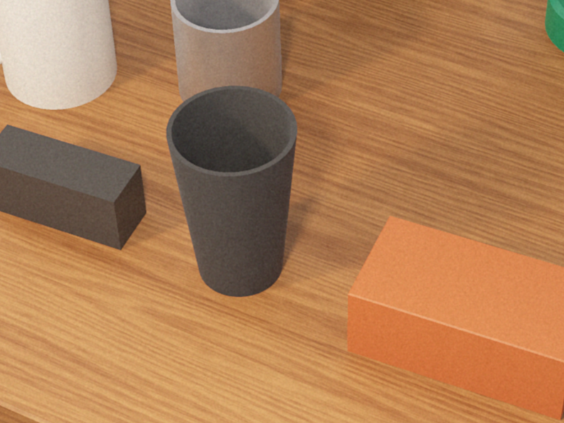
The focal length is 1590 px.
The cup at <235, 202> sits 34.8 inches from the camera.
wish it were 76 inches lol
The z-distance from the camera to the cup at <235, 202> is 34.8 inches.
